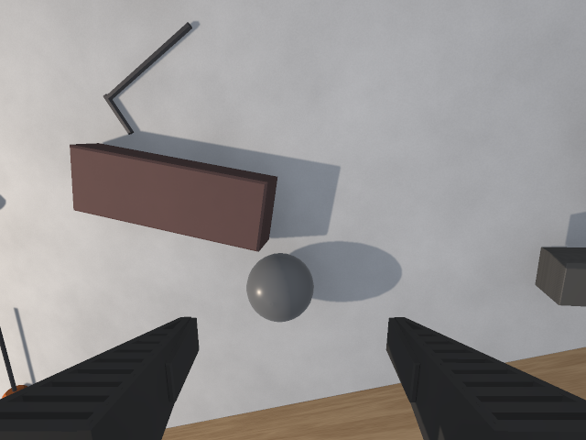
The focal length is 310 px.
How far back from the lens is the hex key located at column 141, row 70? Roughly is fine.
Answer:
20 cm
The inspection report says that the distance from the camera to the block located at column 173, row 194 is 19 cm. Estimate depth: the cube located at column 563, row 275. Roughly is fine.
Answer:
16 cm
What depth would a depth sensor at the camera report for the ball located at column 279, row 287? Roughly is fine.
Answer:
18 cm
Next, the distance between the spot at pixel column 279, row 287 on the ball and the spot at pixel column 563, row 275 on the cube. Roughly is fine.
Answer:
15 cm
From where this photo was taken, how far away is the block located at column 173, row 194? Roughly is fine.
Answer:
19 cm
